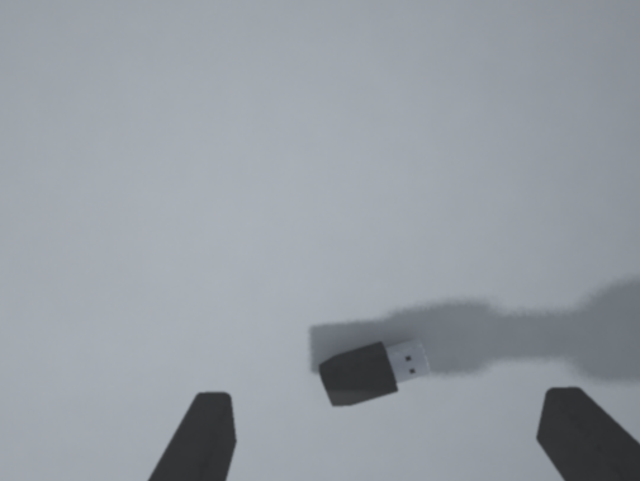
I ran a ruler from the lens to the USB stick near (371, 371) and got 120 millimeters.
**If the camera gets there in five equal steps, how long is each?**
24 millimeters

